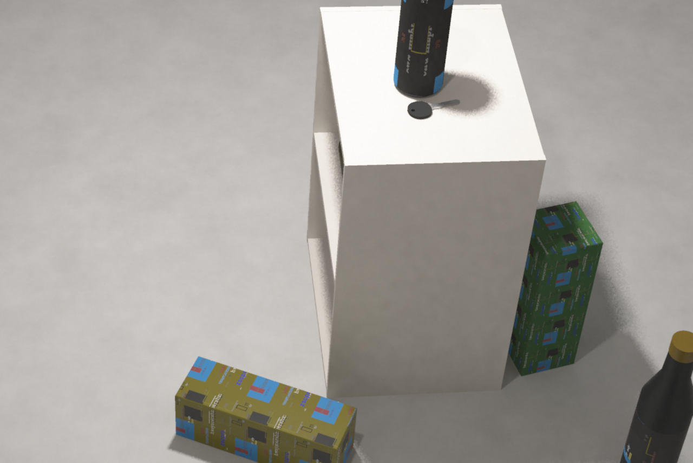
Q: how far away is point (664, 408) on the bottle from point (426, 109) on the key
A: I'd say 40 centimetres.
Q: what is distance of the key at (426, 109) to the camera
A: Roughly 166 centimetres from the viewpoint.
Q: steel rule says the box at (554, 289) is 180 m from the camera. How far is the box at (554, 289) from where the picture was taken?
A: It looks closer to 180 centimetres, so I'd double-check that 180 m.
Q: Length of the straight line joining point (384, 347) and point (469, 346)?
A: Close to 10 centimetres.
